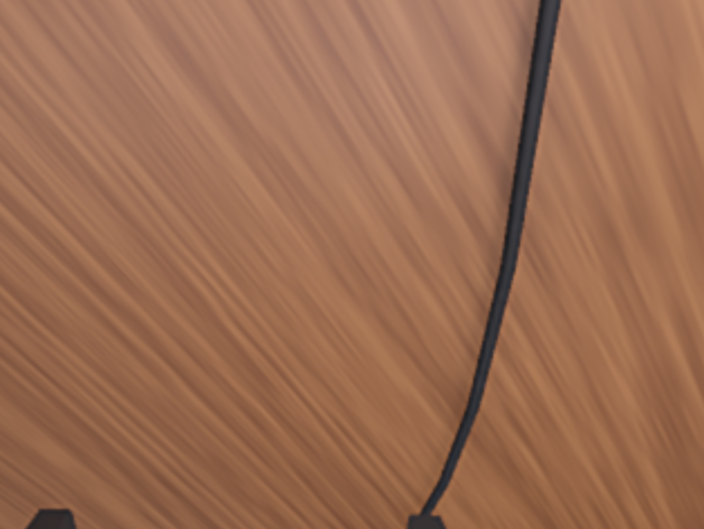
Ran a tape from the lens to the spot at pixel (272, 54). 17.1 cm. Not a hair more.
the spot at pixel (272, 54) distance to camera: 17.1 cm
